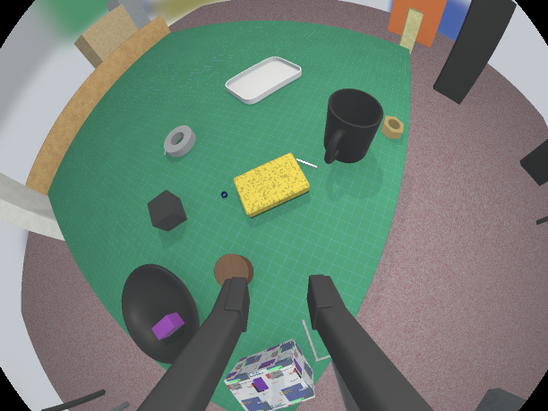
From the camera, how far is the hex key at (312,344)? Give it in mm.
Roughly 221 millimetres
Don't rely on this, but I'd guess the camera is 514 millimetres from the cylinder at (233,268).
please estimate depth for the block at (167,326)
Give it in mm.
Roughly 222 millimetres
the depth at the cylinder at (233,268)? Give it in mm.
Roughly 243 millimetres
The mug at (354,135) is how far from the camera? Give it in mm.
Roughly 231 millimetres
